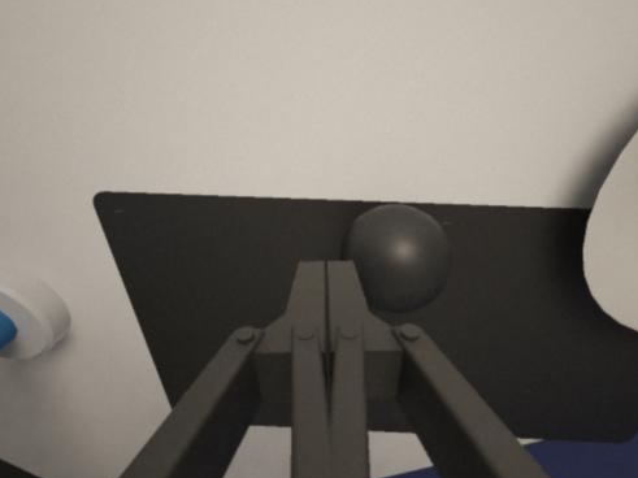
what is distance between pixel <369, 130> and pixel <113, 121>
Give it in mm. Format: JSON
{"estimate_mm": 151}

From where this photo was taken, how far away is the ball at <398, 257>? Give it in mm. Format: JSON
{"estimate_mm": 139}

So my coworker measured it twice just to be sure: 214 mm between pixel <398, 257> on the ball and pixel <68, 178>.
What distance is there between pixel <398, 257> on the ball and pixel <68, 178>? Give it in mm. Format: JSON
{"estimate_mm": 214}

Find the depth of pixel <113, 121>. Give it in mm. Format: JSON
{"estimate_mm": 170}

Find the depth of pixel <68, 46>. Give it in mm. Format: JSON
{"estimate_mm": 153}

